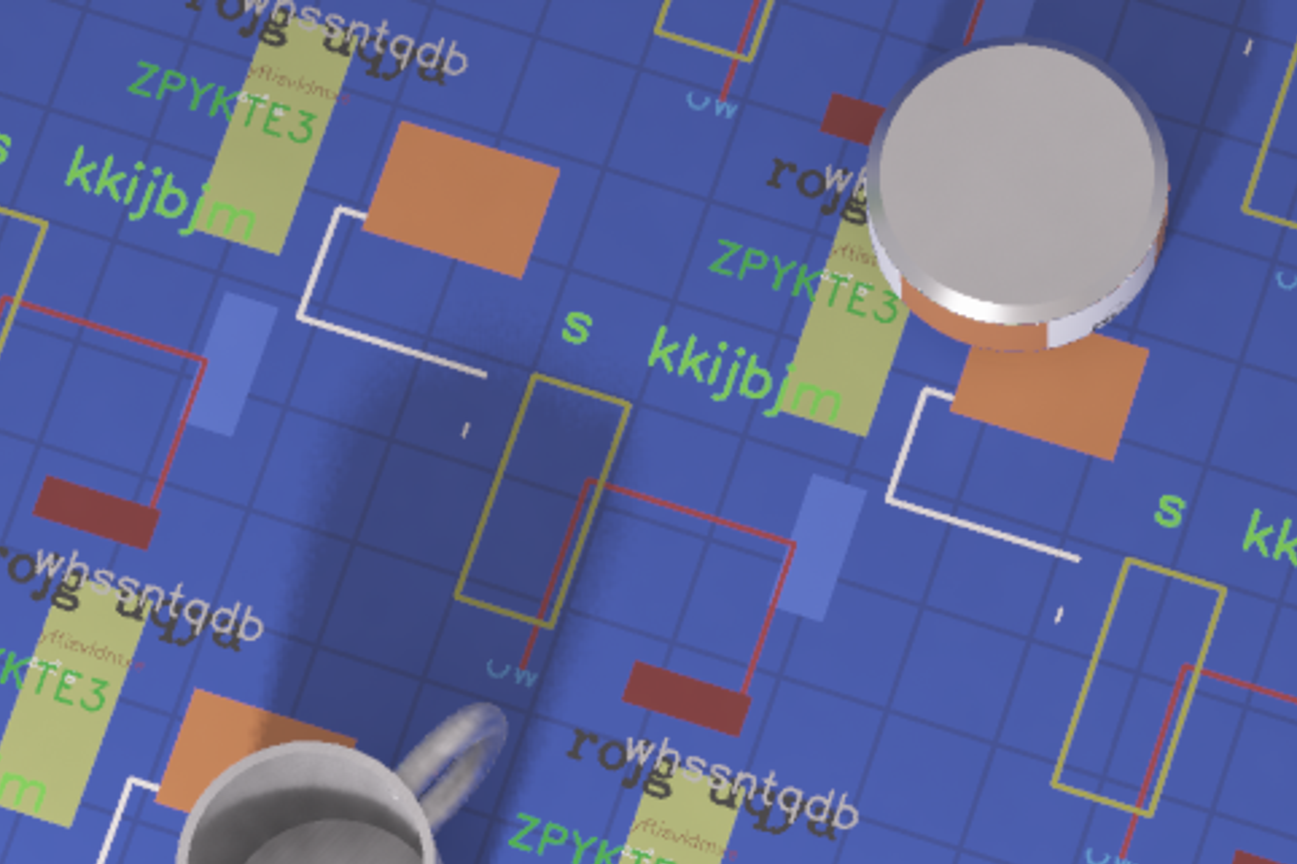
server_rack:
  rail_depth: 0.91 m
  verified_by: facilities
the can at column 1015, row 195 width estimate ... 0.08 m
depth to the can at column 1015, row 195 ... 1.98 m
